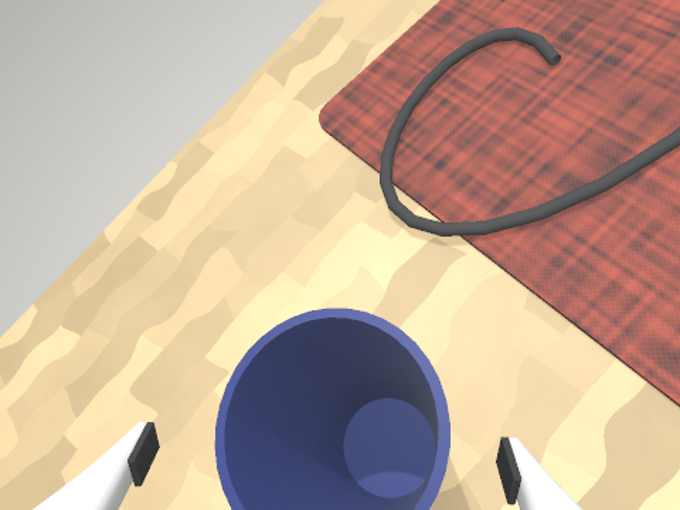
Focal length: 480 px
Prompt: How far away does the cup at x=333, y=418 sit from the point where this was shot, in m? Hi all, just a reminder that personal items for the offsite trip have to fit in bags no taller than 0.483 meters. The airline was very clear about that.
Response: 0.205

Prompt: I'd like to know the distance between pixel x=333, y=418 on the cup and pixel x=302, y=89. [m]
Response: 0.213

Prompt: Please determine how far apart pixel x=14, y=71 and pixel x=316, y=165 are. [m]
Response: 2.429

